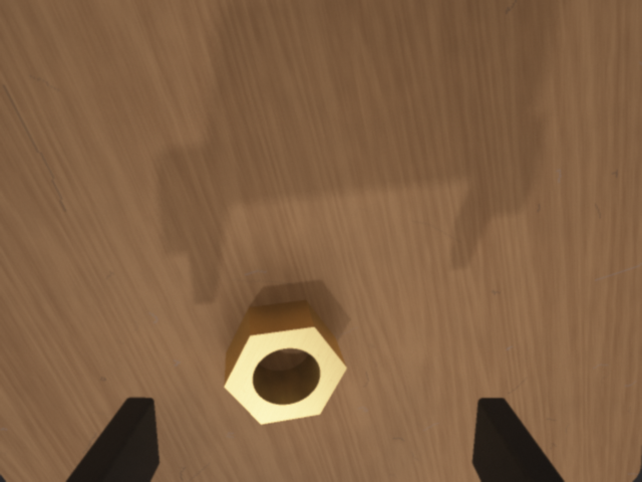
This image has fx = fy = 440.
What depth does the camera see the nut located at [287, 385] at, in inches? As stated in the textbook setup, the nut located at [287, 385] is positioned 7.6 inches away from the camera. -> 7.6 inches
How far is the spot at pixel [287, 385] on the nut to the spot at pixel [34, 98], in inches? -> about 5.7 inches
